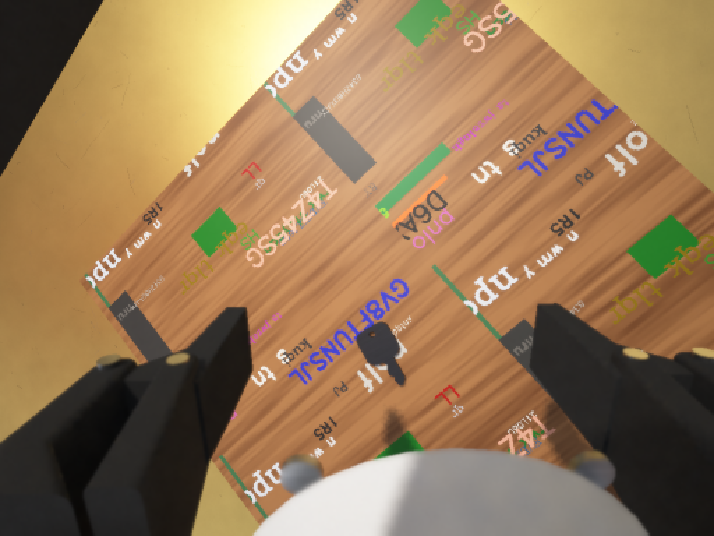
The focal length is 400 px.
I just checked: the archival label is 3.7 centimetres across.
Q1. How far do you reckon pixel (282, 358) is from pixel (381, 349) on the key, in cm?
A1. It's about 7 centimetres.

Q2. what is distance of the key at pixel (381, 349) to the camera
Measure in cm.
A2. About 25.5 centimetres.

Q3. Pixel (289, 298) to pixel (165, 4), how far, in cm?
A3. Somewhere around 23.9 centimetres.

